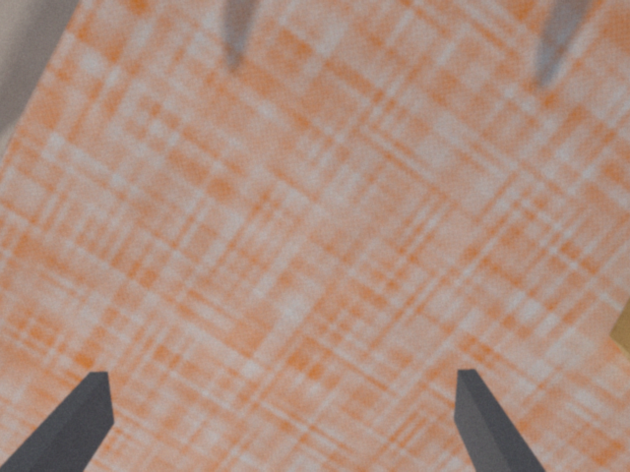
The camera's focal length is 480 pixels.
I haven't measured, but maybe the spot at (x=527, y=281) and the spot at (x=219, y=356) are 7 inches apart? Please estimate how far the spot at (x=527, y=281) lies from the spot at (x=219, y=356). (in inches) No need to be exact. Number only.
5
